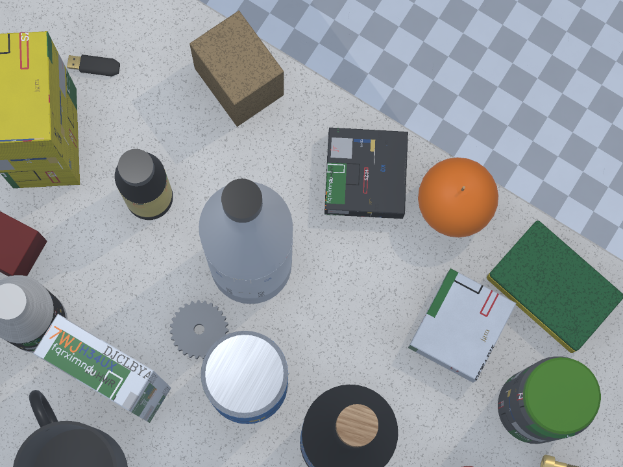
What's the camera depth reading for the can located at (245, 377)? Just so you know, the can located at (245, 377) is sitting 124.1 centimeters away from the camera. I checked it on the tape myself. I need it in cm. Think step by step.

Distance ≈ 124.1 cm (as stated)
No estimate is needed, so the answer is 124.1 cm.
